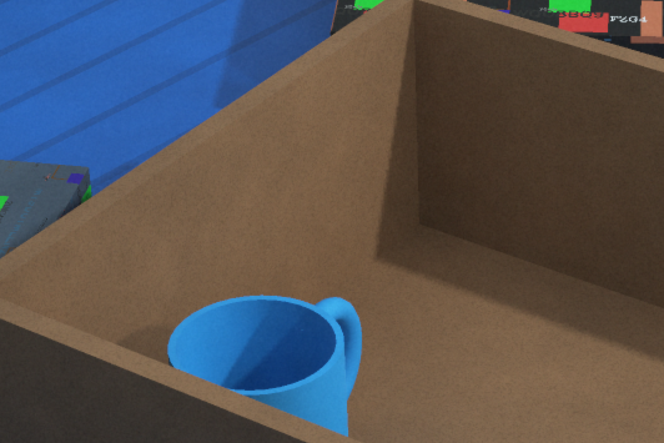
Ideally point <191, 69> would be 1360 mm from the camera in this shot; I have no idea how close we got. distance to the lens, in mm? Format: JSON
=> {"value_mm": 1395}
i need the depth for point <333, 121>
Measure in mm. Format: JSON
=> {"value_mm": 1166}
